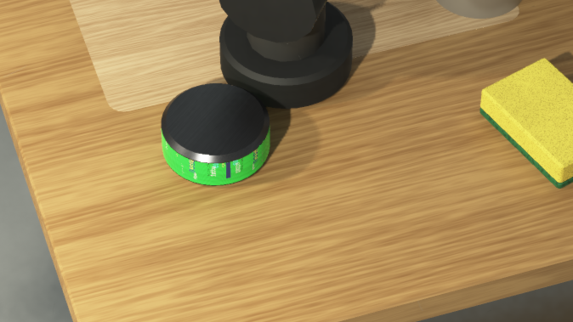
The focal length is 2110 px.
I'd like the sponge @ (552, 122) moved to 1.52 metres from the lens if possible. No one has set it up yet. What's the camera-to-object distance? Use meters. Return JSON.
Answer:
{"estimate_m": 1.65}
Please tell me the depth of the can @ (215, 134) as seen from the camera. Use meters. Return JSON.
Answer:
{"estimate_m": 1.63}
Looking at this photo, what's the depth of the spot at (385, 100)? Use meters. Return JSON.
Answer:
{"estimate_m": 1.71}
